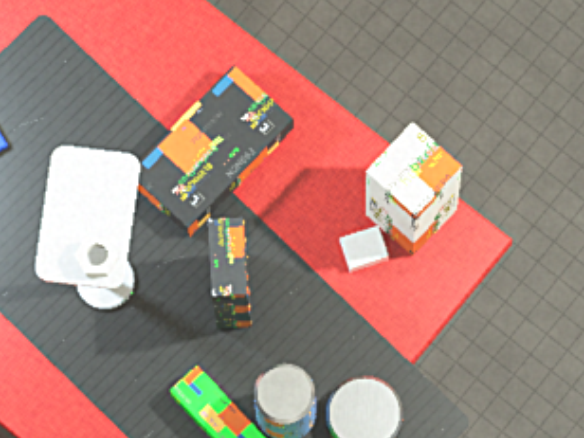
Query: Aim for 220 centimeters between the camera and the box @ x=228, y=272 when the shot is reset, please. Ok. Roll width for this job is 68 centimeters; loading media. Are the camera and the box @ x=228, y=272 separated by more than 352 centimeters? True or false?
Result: true
